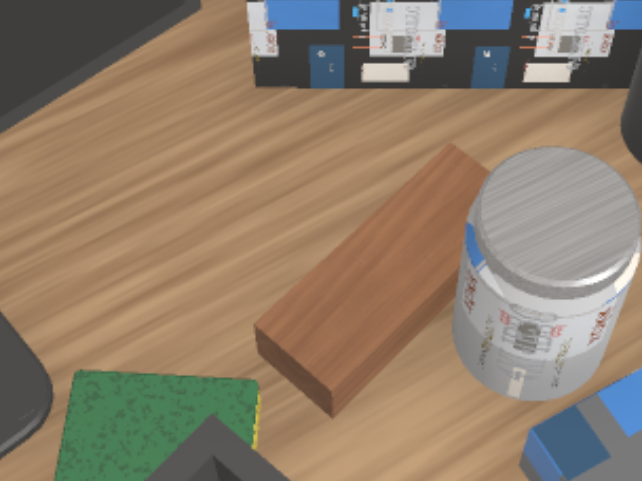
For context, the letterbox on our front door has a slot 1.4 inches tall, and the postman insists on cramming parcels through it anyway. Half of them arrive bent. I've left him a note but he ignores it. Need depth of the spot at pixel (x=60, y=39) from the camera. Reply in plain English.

22.7 inches from the camera.

